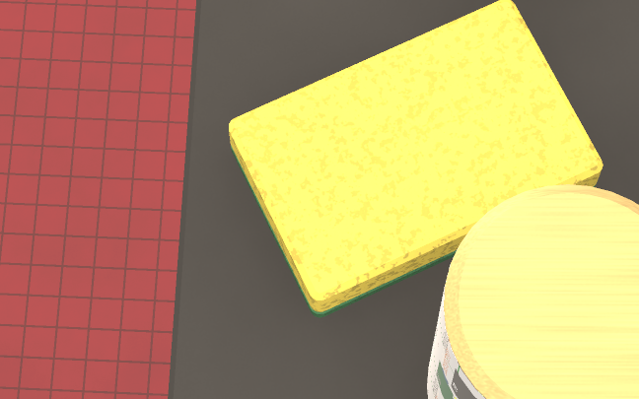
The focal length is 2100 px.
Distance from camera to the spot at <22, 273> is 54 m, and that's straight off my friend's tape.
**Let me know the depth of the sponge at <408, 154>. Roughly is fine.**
~28in

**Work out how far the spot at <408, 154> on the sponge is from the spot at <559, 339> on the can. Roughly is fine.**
~5in

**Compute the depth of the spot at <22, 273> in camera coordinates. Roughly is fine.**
About 54in, going by the photo. Is 54 m a typo?

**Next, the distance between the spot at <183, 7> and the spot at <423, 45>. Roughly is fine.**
~29in

